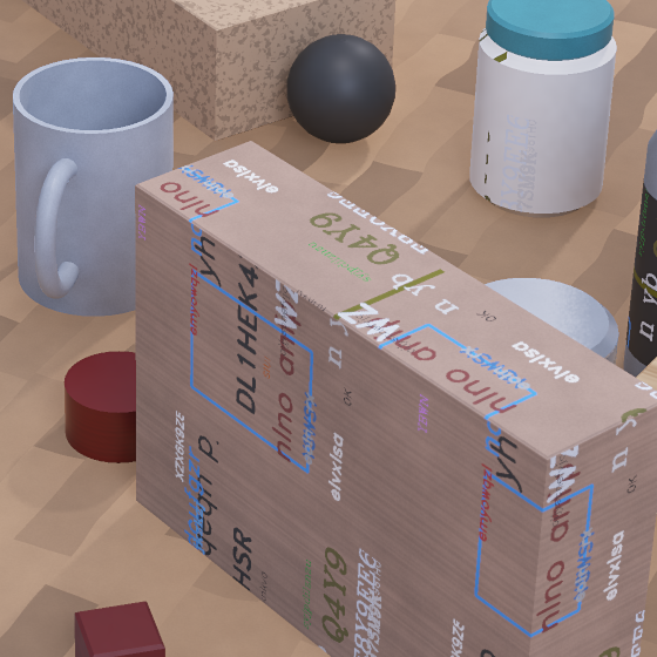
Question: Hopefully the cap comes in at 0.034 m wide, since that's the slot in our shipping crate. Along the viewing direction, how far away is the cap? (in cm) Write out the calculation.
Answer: Physical span ≈ 3.2 cm
Opposite edges: (65, 407), (135, 407)
Apparent span = 135 - 65 = 70 px
Focal length ≈ 2680 px
Distance from the camera = focal length × physical span / apparent span = 2680 × 3.2 / 70 = 122.5 cm
